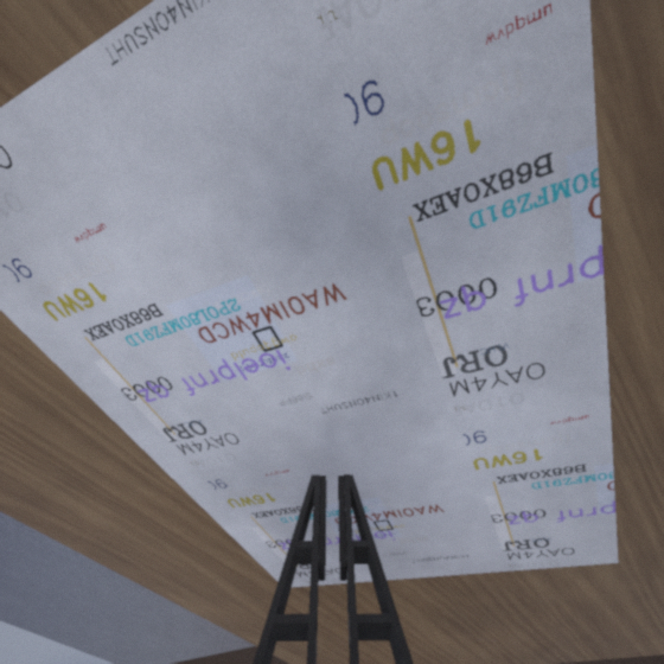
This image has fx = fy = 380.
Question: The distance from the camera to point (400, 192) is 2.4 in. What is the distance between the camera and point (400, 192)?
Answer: 2.4 in

